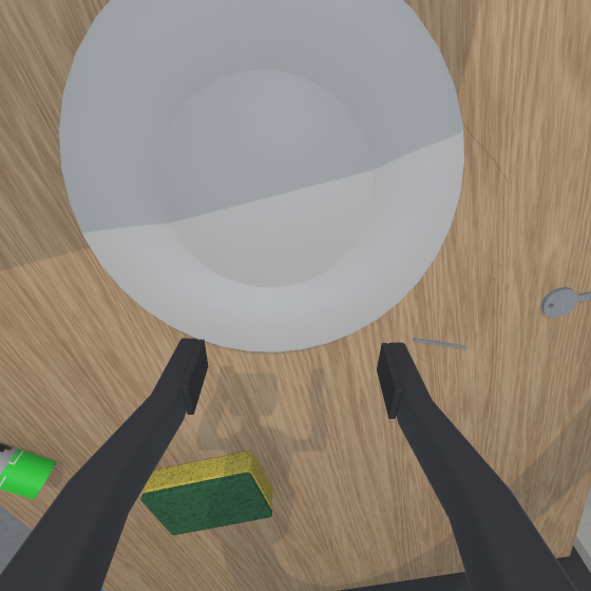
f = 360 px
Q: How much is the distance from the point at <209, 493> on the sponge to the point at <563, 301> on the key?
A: 33.5 centimeters.
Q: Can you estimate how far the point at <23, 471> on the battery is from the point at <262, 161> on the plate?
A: 33.6 centimeters.
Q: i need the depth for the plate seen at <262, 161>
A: 21 centimeters.
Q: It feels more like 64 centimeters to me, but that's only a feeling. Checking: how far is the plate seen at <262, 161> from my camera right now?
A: 21 centimeters.
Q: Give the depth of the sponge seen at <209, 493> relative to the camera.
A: 33.3 centimeters.
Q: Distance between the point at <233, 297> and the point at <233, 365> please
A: 7 centimeters.
